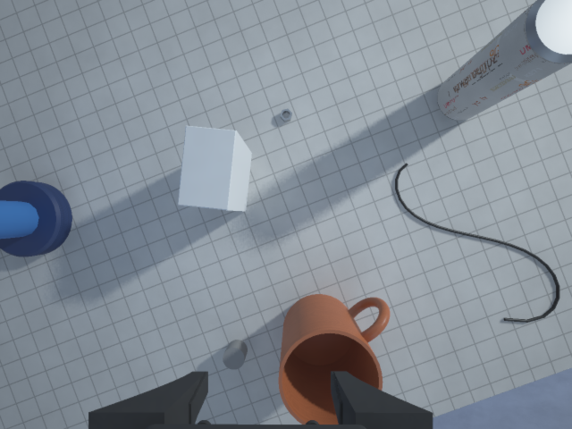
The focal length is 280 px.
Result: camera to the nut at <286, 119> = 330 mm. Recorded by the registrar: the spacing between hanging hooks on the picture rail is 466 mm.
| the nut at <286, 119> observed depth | 330 mm. |
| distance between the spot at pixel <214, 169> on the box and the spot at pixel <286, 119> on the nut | 127 mm. |
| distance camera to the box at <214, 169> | 246 mm. |
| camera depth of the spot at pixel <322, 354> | 332 mm. |
